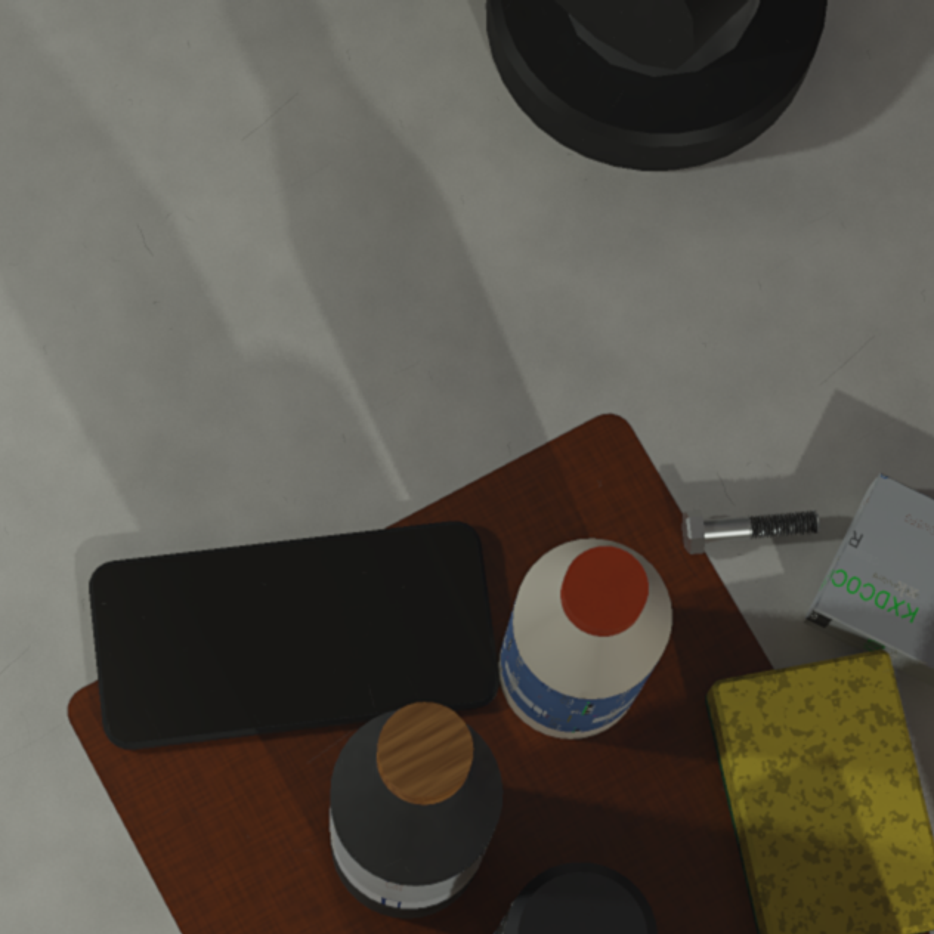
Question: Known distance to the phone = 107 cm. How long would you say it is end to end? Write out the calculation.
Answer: Distance ≈ 107.0 cm (given)
Edge pixels: (96, 658), (489, 611)
Apparent size = √((489 − 96)² + (658 − 611)²) = 396 px
Focal length ≈ 2670 px
Physical size = distance × apparent size / focal length = 107.0 × 396 / 2670 = 15.9 cm
